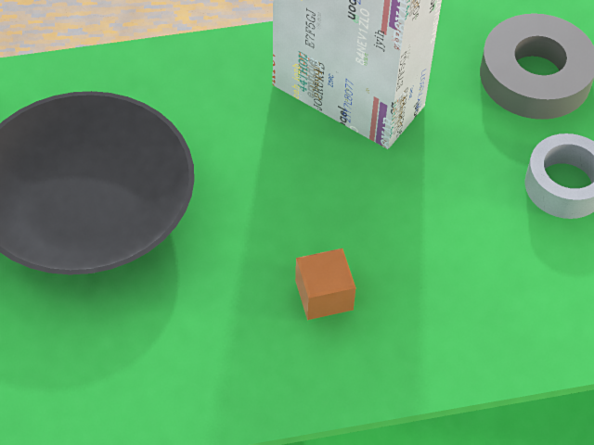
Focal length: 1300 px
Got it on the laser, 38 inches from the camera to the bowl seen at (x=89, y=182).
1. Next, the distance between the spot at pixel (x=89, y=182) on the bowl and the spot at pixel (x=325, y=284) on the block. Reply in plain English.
The Euclidean distance from the spot at pixel (x=89, y=182) on the bowl to the spot at pixel (x=325, y=284) on the block measures 8 inches.
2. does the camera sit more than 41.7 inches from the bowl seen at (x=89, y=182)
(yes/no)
No
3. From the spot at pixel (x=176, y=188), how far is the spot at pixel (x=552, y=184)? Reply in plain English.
In the real scene, the spot at pixel (x=176, y=188) and the spot at pixel (x=552, y=184) are separated by 10.8 inches, point to point.
